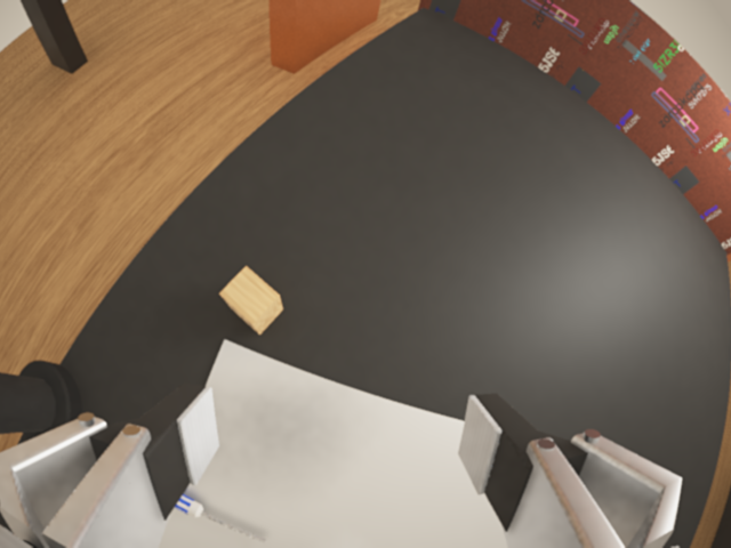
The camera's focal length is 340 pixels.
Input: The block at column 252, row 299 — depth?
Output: Relative to the camera, the block at column 252, row 299 sits at a depth of 0.251 metres.
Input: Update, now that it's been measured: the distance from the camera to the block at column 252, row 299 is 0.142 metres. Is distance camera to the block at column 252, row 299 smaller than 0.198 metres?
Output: yes
